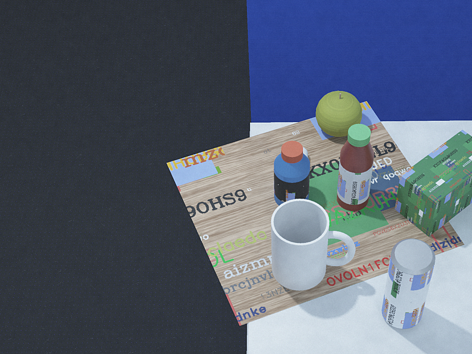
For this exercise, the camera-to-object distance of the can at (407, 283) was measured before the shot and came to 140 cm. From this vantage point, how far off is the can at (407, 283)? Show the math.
Distance: about 140.0 cm (your figure)
So the depth is 140.0 cm.
